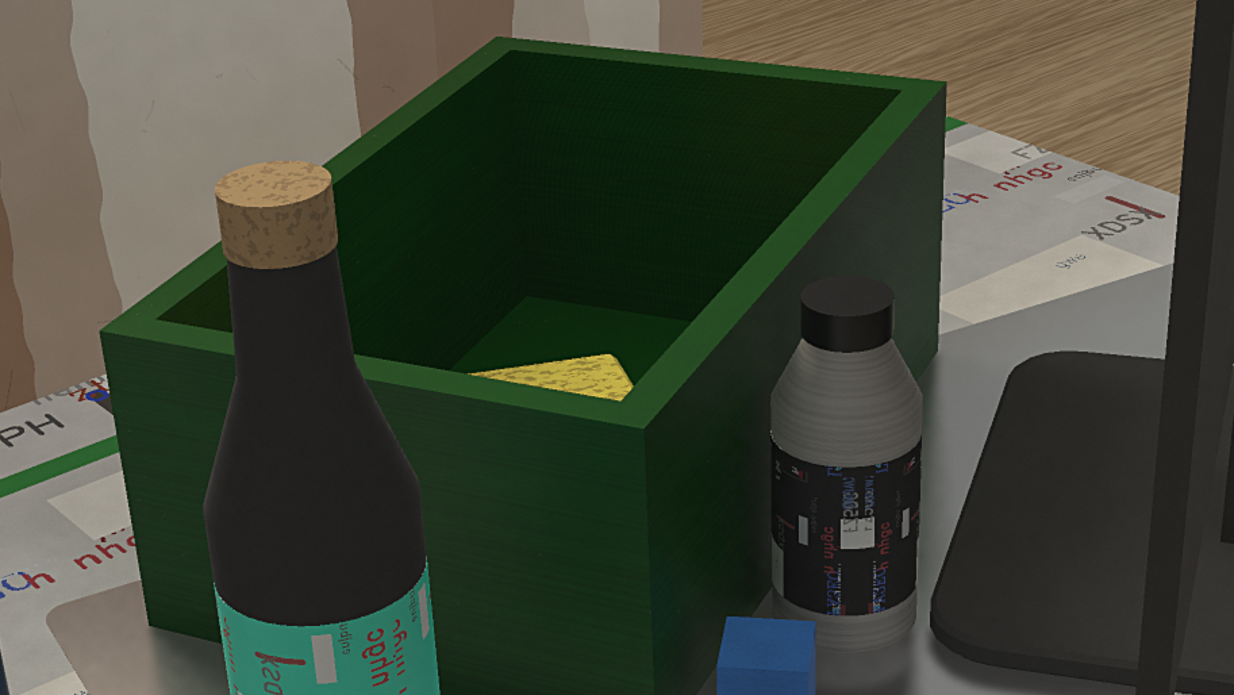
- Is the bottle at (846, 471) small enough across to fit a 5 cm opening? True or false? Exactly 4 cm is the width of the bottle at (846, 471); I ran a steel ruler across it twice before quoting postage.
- True
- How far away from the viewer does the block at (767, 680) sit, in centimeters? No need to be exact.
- 60 cm
